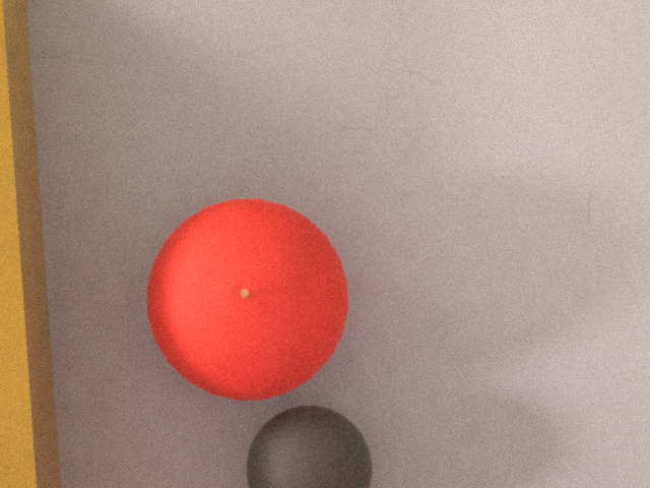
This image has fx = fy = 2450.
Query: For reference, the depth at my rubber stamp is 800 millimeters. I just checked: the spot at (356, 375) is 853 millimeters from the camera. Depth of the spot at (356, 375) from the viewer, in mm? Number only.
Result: 853
